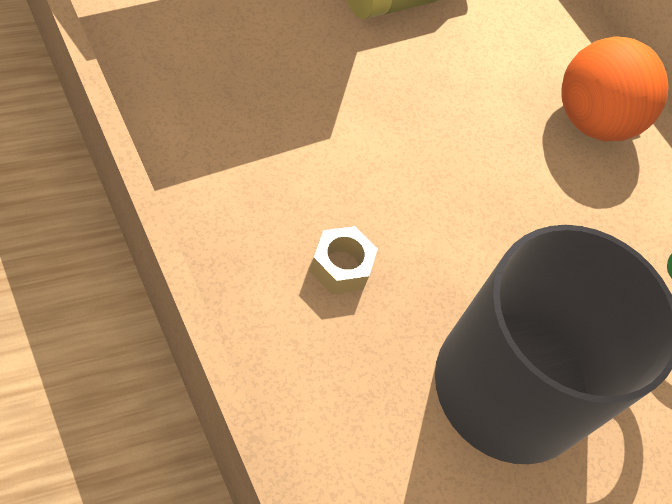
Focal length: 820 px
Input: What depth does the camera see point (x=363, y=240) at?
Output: 45.9 centimetres or so.
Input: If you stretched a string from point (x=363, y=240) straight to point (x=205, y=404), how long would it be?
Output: Roughly 13.5 centimetres.
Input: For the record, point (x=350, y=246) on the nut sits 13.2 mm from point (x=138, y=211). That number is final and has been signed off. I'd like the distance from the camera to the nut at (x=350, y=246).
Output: Its depth is about 46.6 centimetres.
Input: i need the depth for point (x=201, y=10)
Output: It's roughly 54.7 centimetres from the lens.
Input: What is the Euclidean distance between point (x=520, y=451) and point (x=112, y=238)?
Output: I'd say 24.6 centimetres.
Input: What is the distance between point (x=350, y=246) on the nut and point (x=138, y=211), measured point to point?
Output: Roughly 13.2 centimetres. The 13.2 mm figure must have the wrong number or unit.
